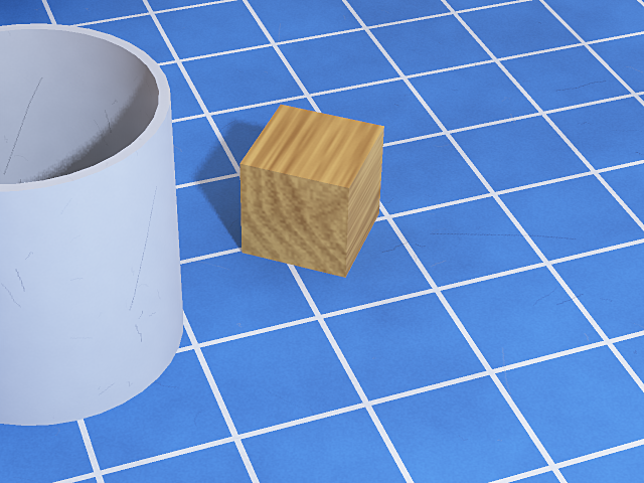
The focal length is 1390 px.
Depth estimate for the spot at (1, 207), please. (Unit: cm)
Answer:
33.8
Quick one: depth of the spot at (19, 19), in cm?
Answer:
55.8
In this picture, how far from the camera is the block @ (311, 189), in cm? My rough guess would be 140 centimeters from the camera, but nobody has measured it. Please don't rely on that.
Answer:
42.1
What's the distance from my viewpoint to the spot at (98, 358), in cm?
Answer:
37.8
